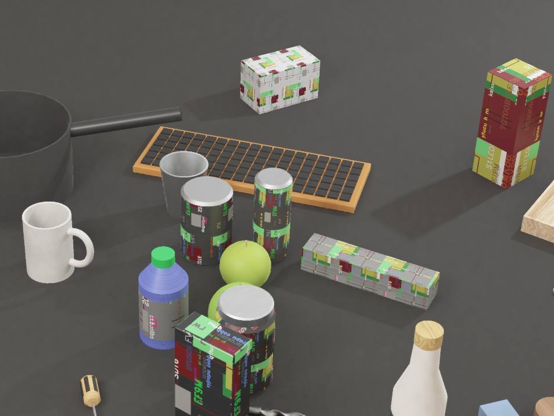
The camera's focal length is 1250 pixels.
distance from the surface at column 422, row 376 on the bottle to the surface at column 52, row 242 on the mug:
2 ft.
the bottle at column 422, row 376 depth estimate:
4 ft.
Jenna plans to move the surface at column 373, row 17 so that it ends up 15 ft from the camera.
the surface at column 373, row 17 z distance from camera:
8 ft.
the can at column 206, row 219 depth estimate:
6 ft.
